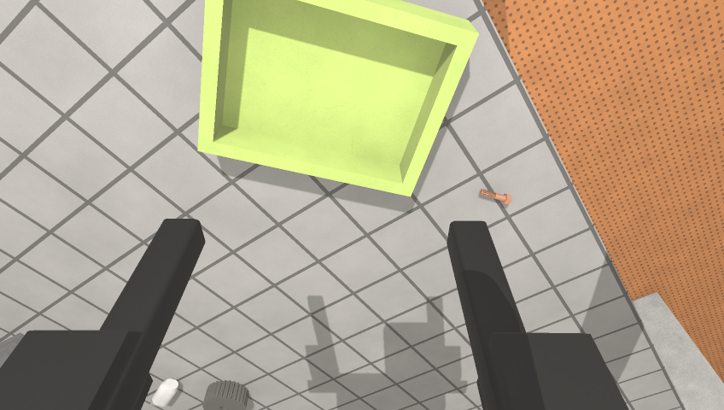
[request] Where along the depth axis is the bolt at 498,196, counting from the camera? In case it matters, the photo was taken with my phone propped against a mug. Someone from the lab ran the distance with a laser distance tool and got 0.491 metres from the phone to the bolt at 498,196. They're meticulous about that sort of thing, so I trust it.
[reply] Based on your figure, 0.491 metres.
